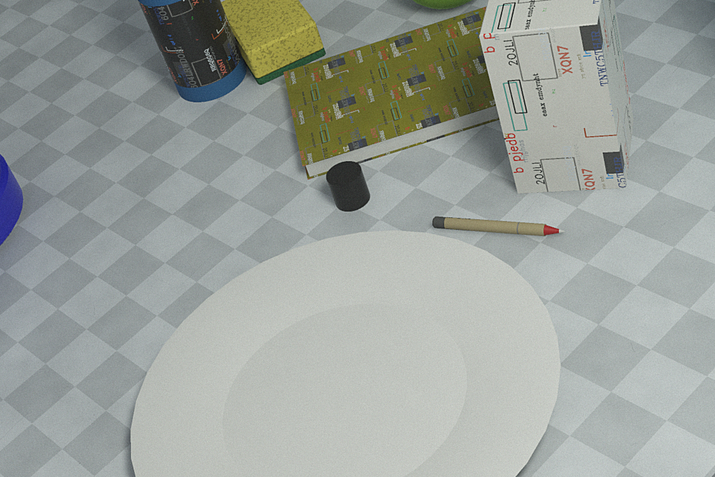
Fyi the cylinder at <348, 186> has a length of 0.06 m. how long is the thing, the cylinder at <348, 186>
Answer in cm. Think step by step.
Actual size ≈ 6.0 cm (as stated)
There's nothing to calculate: the length is 6.0 cm.
